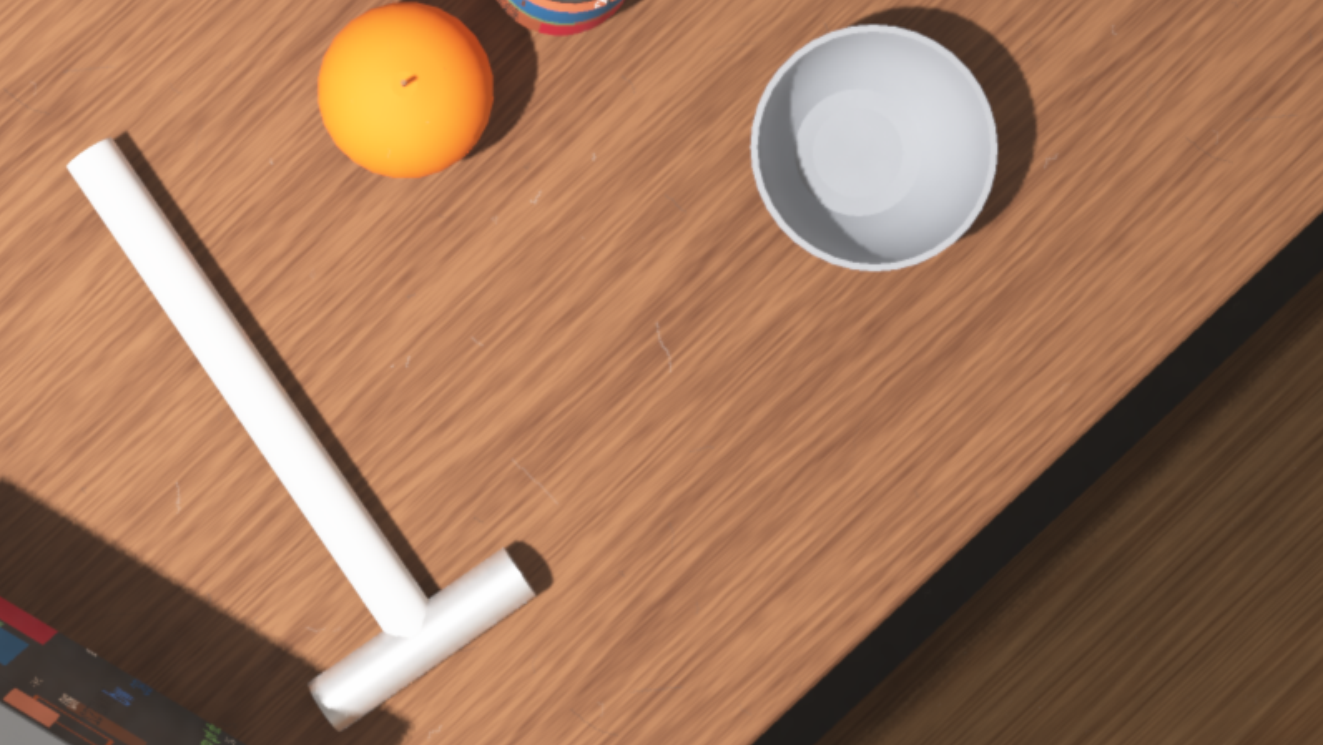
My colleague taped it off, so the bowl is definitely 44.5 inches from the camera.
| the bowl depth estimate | 44.5 inches |
